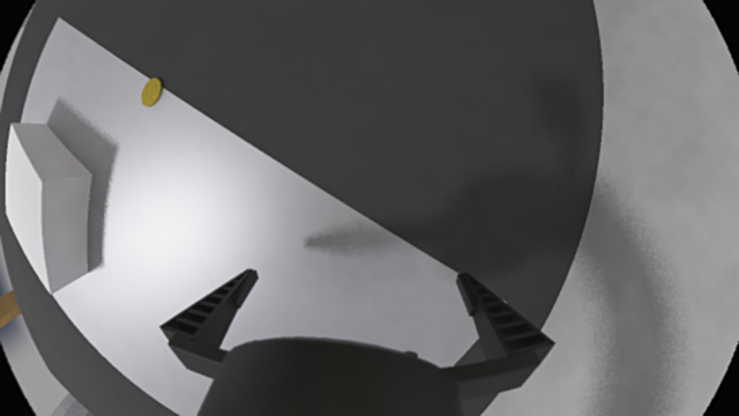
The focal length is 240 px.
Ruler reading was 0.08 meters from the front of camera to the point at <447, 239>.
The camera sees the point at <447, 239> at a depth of 0.08 meters.
